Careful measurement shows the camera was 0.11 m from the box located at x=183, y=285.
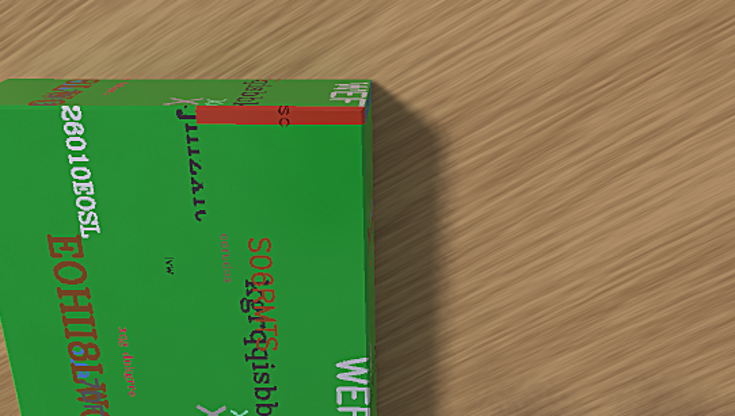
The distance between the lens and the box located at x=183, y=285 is 0.11 m.
